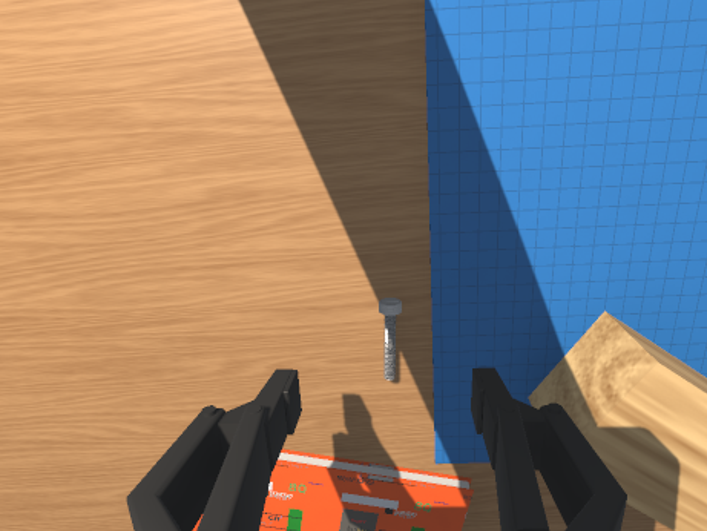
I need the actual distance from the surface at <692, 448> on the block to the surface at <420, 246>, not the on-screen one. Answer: approximately 145 mm
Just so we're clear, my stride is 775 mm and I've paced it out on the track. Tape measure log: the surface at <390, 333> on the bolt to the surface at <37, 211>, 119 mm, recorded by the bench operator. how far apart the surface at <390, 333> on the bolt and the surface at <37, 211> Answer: 119 mm
